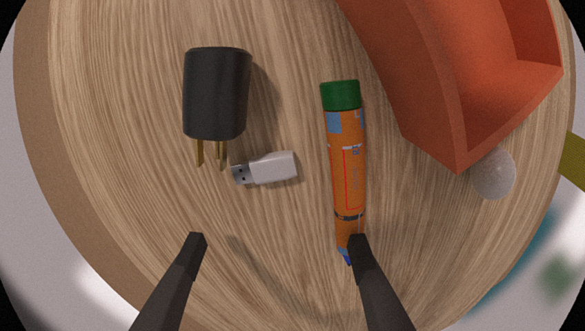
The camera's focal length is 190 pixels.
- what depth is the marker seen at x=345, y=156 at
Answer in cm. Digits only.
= 8.7
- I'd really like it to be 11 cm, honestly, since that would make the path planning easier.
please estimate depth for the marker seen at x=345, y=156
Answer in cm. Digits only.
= 8.7
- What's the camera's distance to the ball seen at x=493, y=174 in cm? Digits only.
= 7.6
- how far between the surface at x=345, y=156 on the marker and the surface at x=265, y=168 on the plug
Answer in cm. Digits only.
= 4.1
